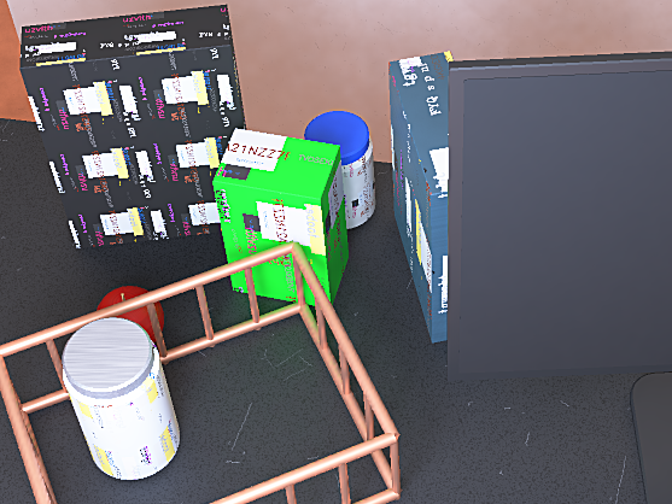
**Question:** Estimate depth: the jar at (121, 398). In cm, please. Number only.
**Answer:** 115.4

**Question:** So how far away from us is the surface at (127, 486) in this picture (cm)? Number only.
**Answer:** 124.9

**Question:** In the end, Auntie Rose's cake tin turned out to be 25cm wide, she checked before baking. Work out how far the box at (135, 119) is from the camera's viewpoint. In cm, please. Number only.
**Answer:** 128.4

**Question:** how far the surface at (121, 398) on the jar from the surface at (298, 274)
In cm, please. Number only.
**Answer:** 22.7

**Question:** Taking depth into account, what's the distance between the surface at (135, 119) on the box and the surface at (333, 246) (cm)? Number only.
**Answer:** 21.2

